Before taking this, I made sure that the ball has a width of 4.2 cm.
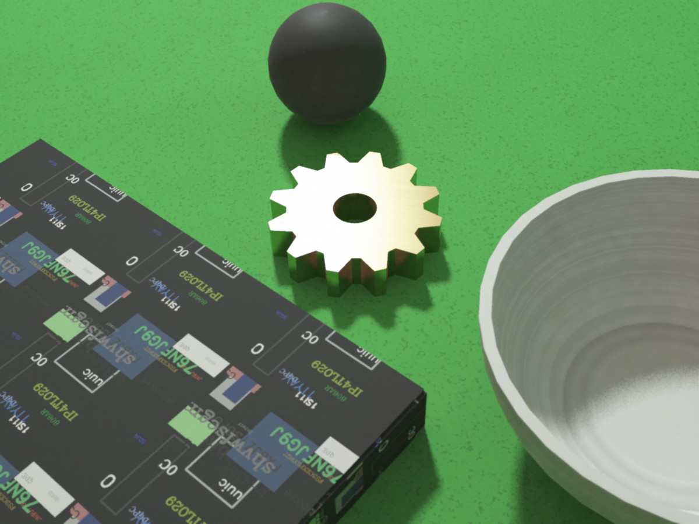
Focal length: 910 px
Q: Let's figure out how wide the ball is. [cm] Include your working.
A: Actual size = 4.2 cm (given)
So the width is 4.2 cm.
